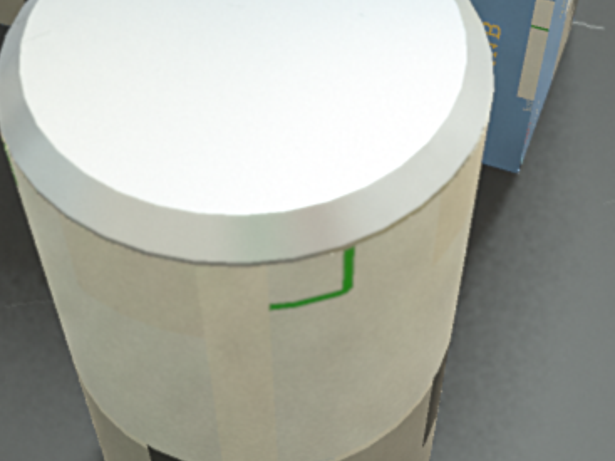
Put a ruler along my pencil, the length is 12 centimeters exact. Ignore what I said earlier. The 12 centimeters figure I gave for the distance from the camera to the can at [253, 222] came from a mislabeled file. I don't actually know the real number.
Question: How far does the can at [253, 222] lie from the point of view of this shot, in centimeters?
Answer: ~13.3 centimetres.

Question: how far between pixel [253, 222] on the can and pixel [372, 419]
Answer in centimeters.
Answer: ~5.5 centimetres.

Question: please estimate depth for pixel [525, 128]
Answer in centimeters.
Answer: ~27.9 centimetres.

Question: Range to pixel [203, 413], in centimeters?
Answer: ~16.5 centimetres.

